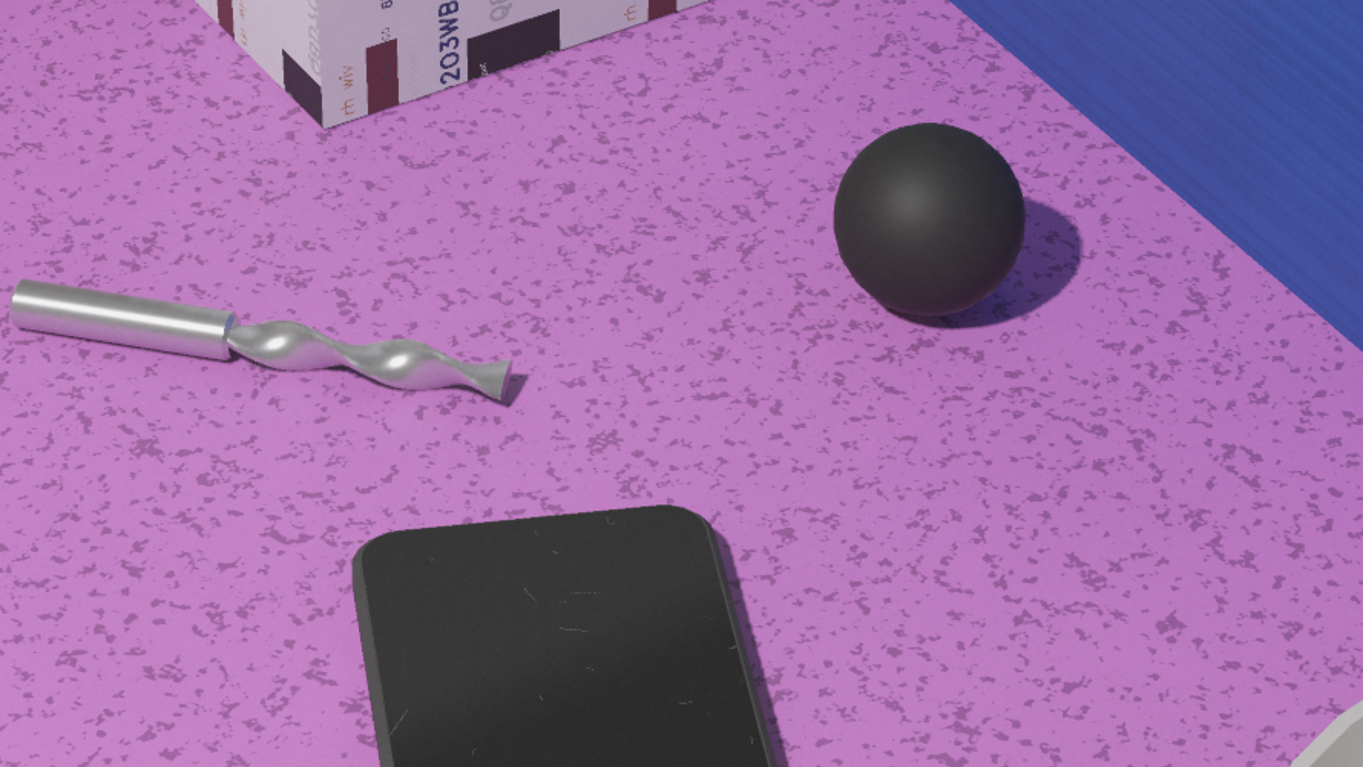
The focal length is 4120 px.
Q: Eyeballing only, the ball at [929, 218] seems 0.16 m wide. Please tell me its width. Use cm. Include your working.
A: Distance from the camera ≈ 86.9 cm
Endpoints: (833, 219), (1024, 219)
Size in the image = 1024 − 833 = 191 px
Real size = distance from the camera × size in the image / focal length = 86.9 × 191 / 4120 = 4.0 cm
